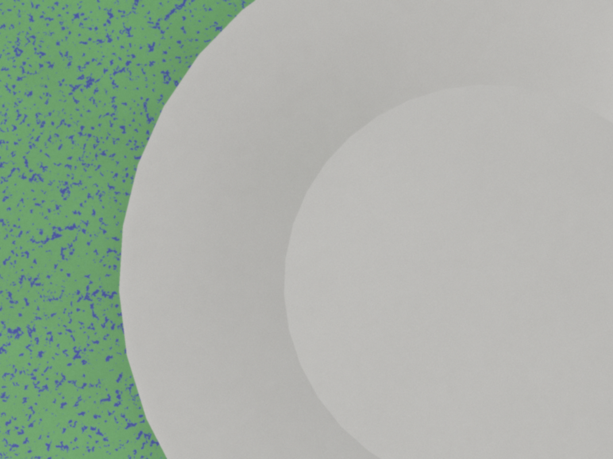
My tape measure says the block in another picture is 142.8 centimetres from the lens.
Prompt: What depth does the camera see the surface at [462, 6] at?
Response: 53.2 centimetres

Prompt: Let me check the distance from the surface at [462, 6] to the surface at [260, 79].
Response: 5.4 centimetres

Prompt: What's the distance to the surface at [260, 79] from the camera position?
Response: 52.4 centimetres

